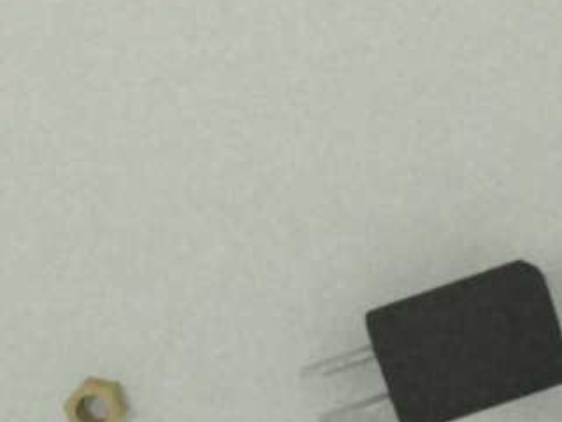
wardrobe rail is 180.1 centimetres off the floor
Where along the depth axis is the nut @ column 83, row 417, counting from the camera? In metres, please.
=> about 0.194 m
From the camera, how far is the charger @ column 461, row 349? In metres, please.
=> about 0.167 m
